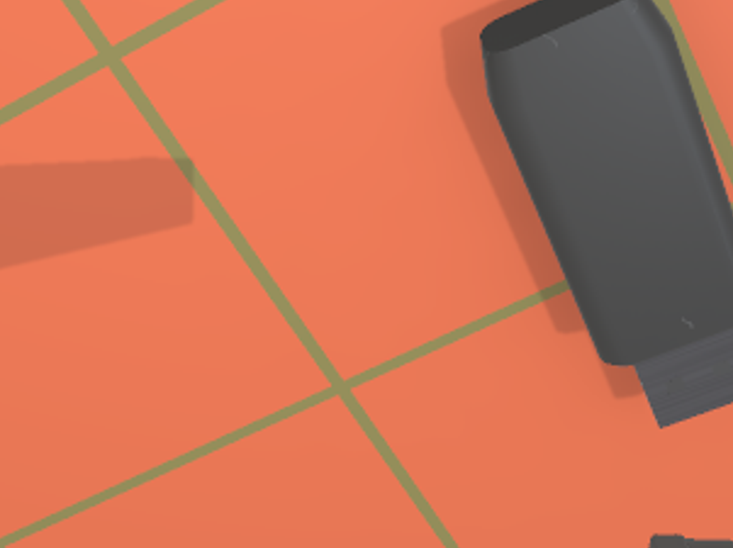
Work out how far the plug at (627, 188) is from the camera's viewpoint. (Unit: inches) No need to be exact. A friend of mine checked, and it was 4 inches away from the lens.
4
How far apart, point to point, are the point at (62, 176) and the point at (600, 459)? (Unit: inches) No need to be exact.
2
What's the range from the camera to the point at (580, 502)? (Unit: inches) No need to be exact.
5
